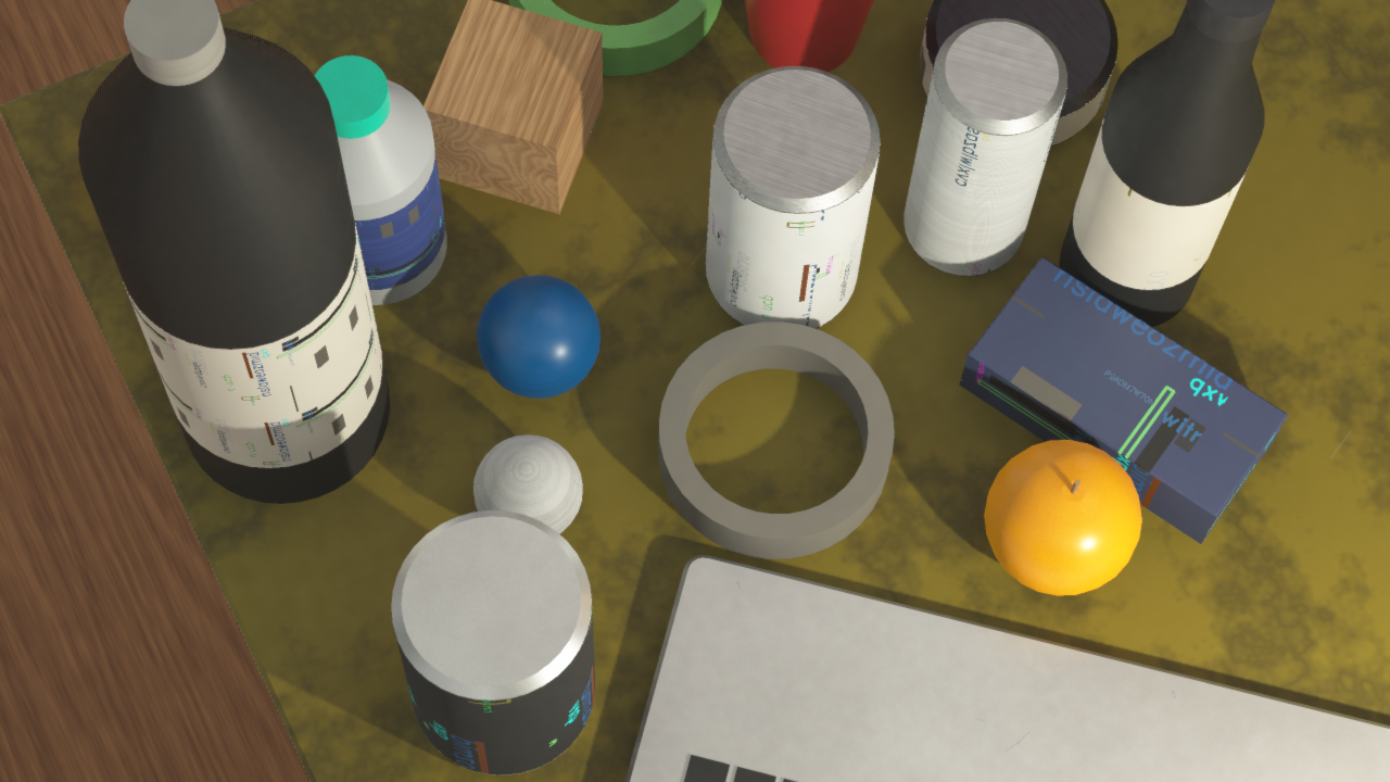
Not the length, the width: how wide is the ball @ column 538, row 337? about 5.1 centimetres
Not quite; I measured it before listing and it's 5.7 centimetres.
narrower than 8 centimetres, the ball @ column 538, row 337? yes
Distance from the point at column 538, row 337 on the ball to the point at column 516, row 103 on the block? about 11.8 centimetres
